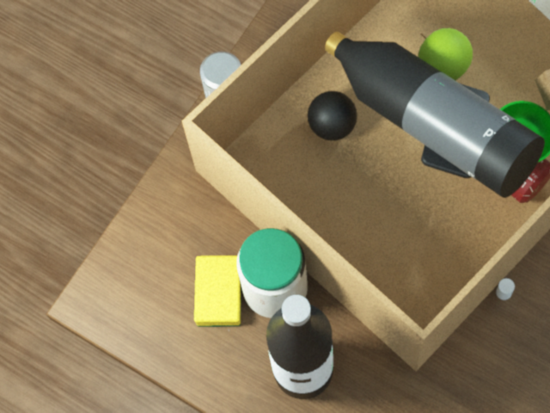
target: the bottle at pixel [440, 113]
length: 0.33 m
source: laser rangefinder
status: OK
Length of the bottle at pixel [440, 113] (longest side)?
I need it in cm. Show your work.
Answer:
Physical size = 33.0 cm, as given
No estimate is needed, so the answer is 33.0 cm.
